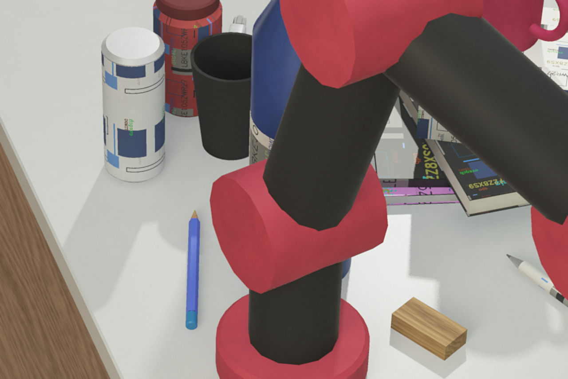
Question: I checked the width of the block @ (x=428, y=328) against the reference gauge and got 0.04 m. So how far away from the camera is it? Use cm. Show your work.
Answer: Physical size ≈ 4.0 cm (given)
Edges: (418, 344), (438, 312)
Size in pixels = √((438 - 418)² + (344 - 312)²) = 38 px
Focal length ≈ 2270 px
Depth = focal length × physical size / size in pixels = 2270 × 4.0 / 38 = 238.9 cm
